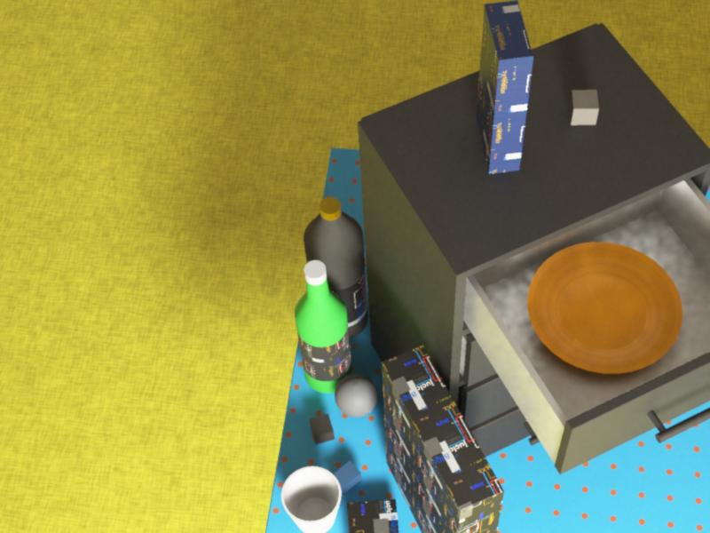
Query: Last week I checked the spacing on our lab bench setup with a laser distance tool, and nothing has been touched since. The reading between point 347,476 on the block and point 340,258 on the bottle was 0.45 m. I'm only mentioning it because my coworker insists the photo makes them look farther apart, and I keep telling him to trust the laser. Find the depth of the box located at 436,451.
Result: 1.96 m
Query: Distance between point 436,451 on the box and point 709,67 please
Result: 2.63 m
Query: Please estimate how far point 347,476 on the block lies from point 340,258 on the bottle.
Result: 0.45 m
